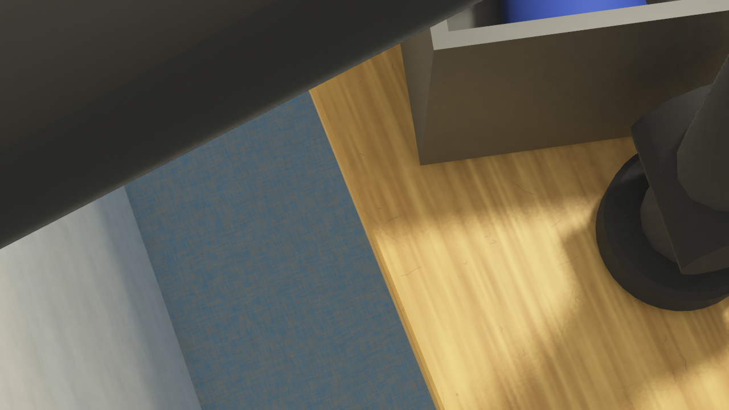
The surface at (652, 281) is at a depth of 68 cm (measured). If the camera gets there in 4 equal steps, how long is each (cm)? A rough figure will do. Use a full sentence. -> It works out to 17 cm.
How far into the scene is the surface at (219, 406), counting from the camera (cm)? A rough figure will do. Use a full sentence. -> The range from the camera to the surface at (219, 406) is 160 cm.
